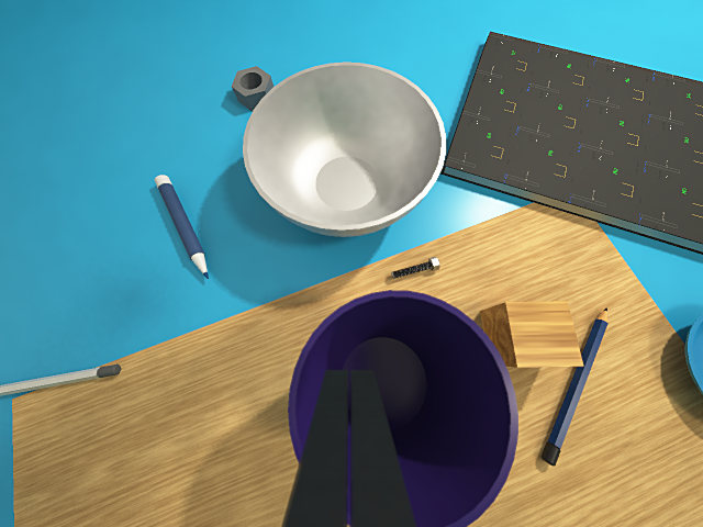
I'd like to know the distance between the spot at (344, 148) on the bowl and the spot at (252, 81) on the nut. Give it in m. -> 0.117m
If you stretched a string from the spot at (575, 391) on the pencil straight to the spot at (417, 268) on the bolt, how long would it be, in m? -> 0.128m
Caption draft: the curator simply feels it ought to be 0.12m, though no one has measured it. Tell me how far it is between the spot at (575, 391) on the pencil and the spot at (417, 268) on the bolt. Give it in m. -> 0.128m
